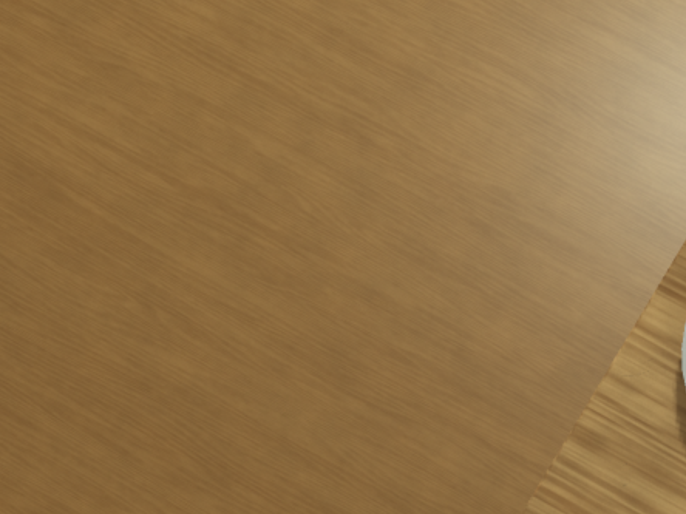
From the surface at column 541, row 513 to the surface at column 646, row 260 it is 109 cm.
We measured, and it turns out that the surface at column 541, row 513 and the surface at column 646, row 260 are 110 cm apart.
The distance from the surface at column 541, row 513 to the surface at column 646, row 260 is 110 cm.
